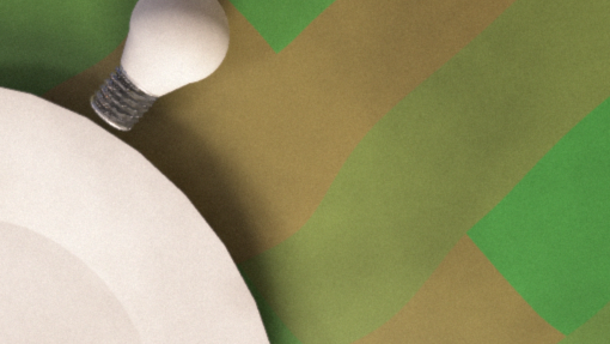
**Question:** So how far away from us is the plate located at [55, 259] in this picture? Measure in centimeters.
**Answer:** Around 19.4 centimetres

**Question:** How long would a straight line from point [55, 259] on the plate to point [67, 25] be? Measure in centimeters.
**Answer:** Around 8.9 centimetres

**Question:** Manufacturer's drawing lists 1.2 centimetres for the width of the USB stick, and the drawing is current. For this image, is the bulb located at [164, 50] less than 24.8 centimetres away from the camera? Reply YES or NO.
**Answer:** YES

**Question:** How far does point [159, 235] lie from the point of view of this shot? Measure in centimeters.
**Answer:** Around 17.7 centimetres

